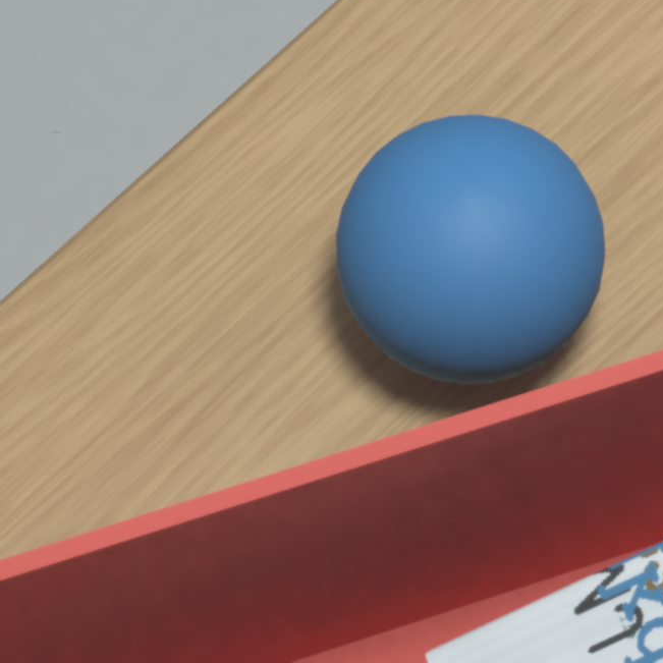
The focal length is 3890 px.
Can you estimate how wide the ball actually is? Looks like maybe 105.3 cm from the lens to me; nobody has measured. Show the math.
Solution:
Distance ~ 95.1 cm
Endpoints: (336, 249), (604, 249)
Apparent size = 604 - 336 = 268 px
Real size = distance * apparent size / focal length = 95.1 * 268 / 3890 = 6.6 cm
